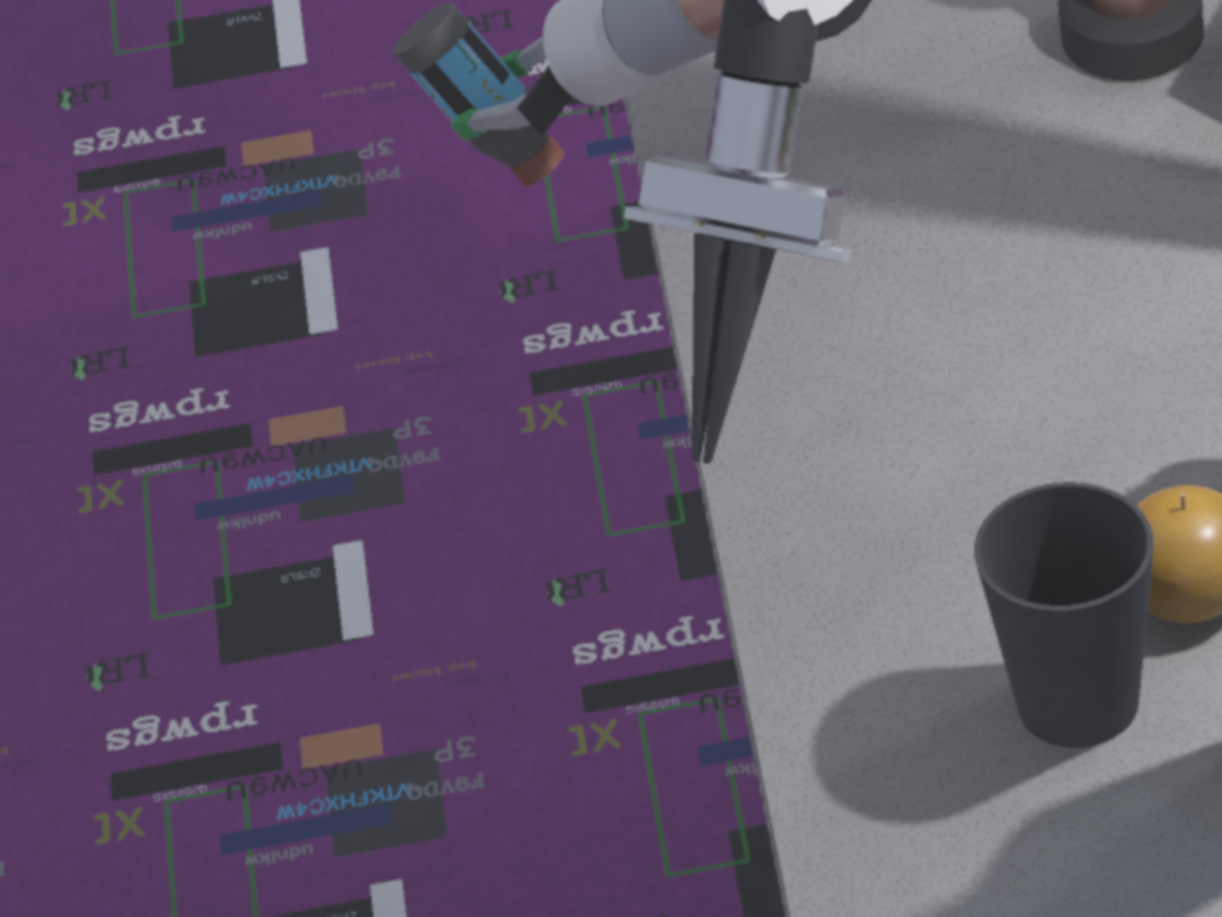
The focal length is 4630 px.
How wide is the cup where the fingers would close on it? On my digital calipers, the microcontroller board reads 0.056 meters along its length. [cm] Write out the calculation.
Depth ≈ 229.4 cm
Edge pixels: (991, 614), (1145, 614)
Size in pixels = 1145 - 991 = 154 px
Actual size = depth * size in pixels / focal length = 229.4 * 154 / 4630 = 7.6 cm
